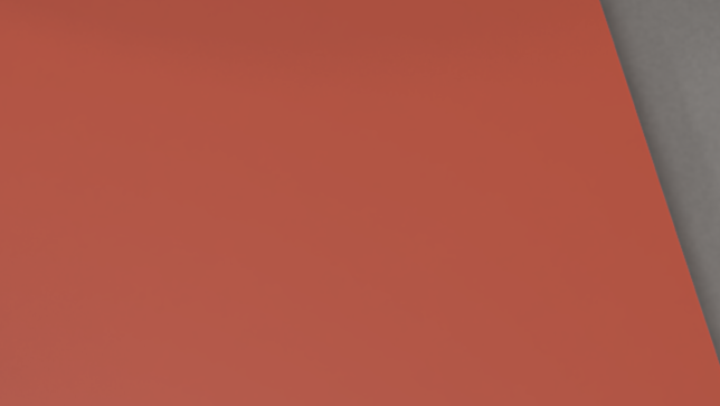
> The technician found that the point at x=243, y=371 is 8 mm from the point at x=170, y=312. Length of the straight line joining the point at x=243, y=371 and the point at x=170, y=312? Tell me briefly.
8 mm, as you mentioned.
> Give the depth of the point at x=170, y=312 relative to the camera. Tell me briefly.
231 mm.
